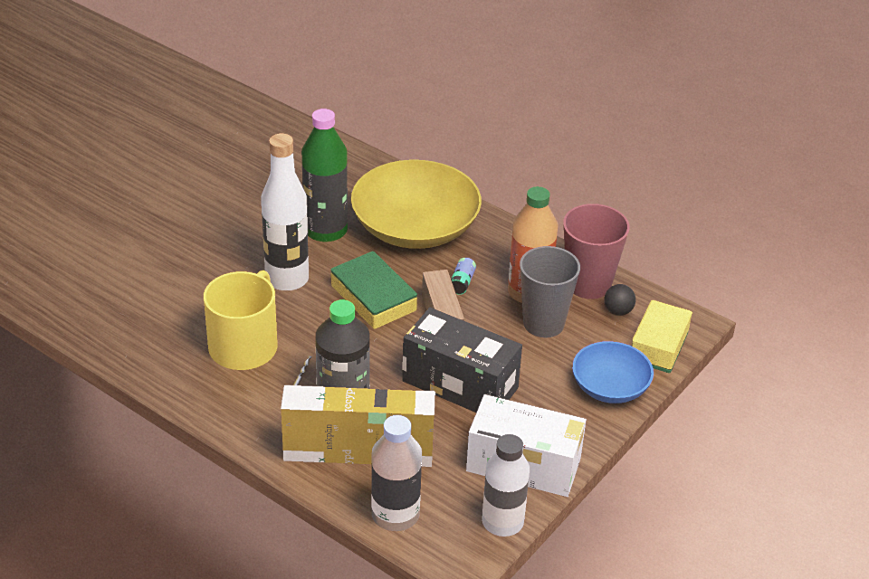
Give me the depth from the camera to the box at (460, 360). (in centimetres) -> 187 cm.
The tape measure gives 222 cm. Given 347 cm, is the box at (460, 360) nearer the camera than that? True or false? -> True.
